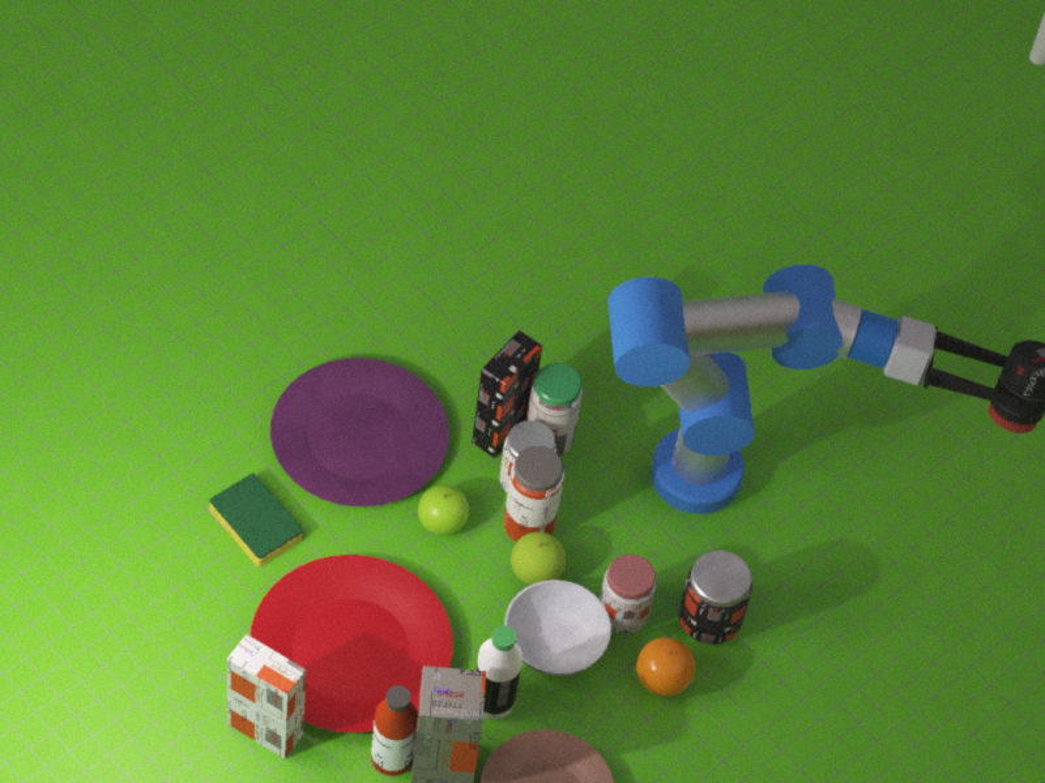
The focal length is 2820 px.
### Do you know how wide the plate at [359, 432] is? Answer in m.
about 0.24m

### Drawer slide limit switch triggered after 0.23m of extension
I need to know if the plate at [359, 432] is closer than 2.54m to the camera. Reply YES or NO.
NO

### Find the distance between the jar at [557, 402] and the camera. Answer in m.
about 3.77m

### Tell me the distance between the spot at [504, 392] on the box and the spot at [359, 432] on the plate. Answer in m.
about 0.25m

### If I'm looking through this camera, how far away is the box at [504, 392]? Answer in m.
about 3.75m

